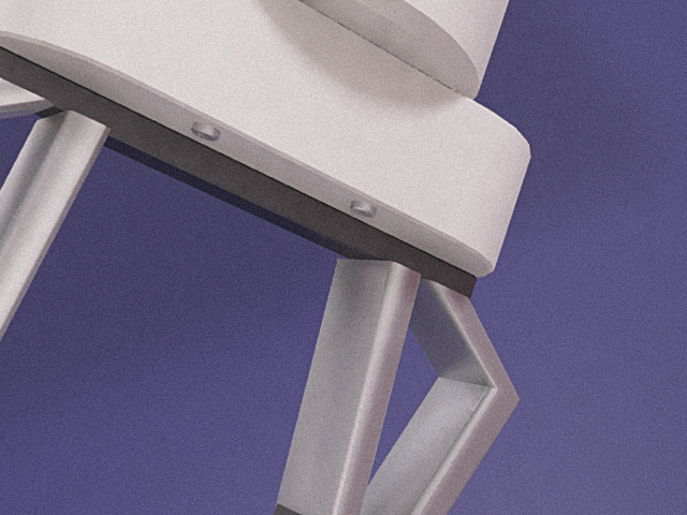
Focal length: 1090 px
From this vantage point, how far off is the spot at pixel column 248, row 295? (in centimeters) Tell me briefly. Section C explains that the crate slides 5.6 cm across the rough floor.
139.3 cm from the camera.
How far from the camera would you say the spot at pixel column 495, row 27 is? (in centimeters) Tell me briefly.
Estimated at 20.5 cm.
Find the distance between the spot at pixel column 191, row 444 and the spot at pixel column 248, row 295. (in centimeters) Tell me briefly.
20.8 cm
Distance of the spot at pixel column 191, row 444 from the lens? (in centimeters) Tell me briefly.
Approximately 130 cm.
